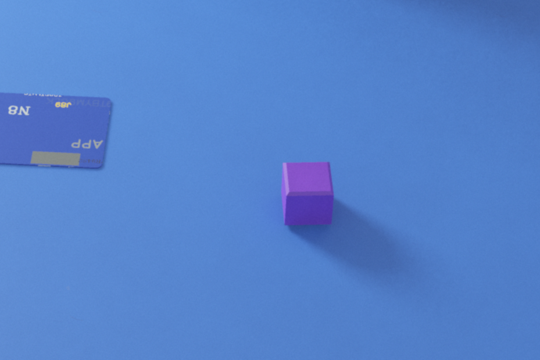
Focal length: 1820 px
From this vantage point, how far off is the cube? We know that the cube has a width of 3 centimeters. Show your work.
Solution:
Actual size = 3.0 cm (your figure)
Opposite edges: (281, 194), (333, 193)
Size in pixels = sqrt((333 - 281)**2 + (194 - 193)**2) = 52 px
Distance = focal length * actual size / size in pixels = 1820 * 3.0 / 52 = 105.0 cm
